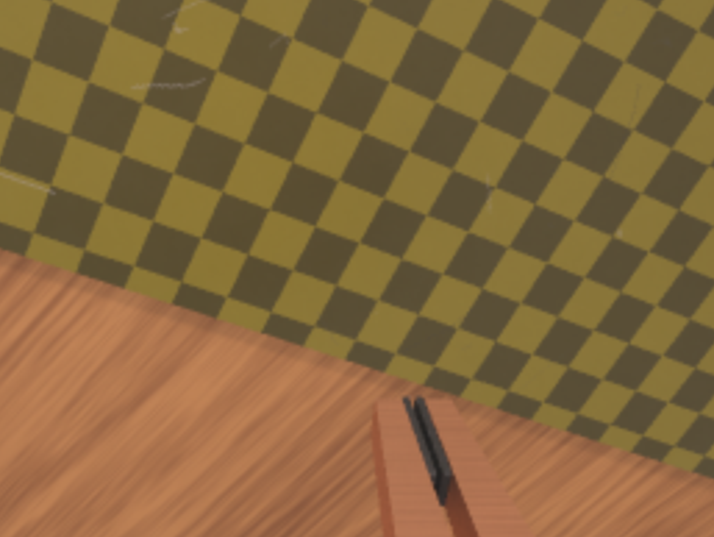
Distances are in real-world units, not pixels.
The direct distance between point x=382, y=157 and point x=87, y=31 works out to 61 mm.
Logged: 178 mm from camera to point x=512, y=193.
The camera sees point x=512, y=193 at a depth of 178 mm.
